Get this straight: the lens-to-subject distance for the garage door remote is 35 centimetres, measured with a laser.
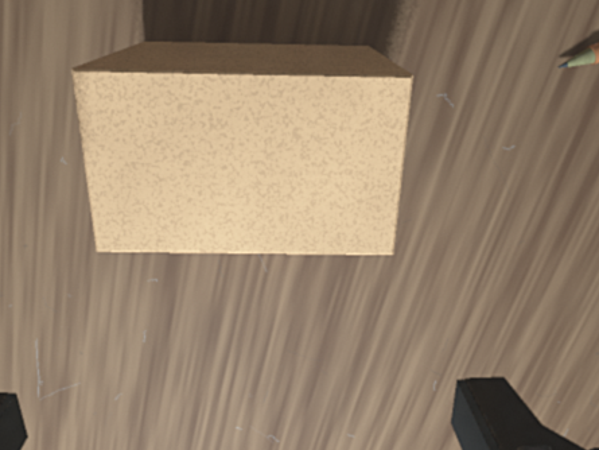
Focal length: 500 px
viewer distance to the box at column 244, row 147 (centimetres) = 14.5
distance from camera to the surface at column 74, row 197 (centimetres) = 23.4
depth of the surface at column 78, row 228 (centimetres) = 24.1
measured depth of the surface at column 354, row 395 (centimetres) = 29.1
